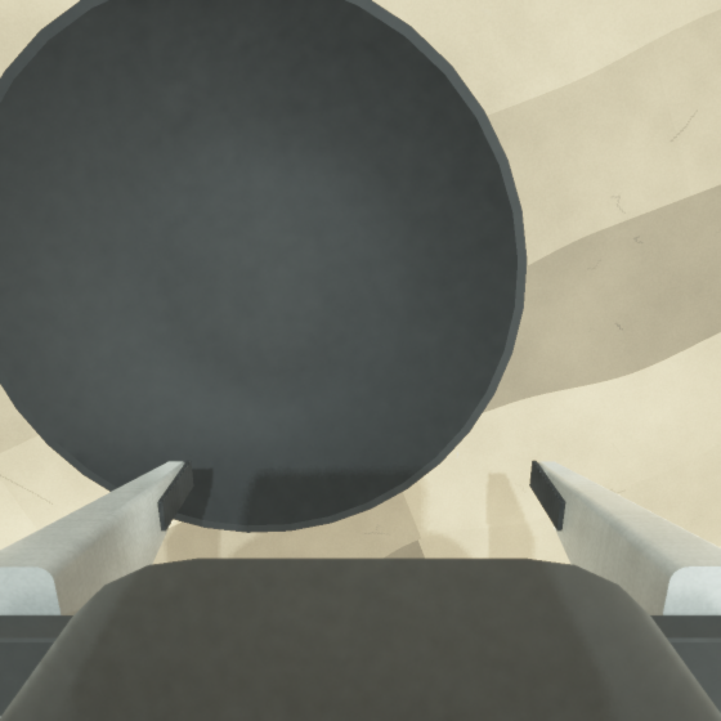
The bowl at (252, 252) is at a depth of 18.6 centimeters.
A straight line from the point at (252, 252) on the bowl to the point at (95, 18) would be 8 centimeters long.
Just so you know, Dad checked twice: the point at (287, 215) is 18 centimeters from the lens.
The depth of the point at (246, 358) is 19.4 centimeters.
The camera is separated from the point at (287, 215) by 18 centimeters.
